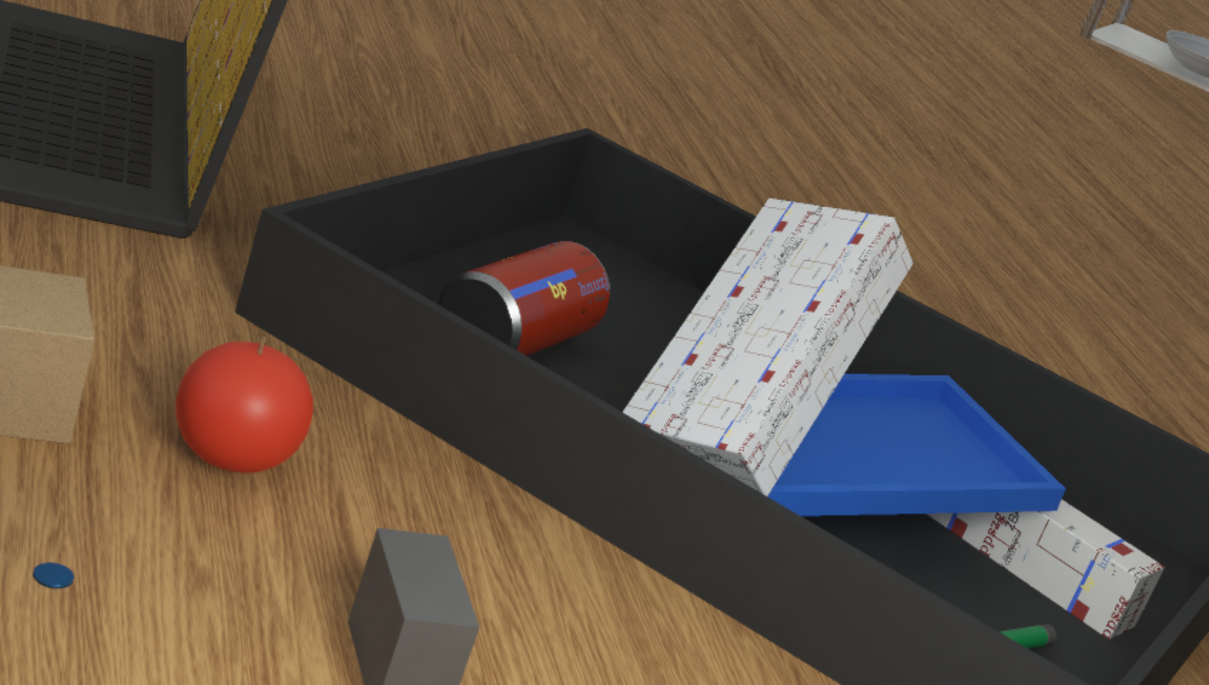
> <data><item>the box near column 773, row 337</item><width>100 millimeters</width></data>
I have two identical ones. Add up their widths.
200 millimeters.
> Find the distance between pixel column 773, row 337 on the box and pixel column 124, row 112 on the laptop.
556 millimeters.
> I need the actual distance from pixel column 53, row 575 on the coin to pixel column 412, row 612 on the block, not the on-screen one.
179 millimeters.
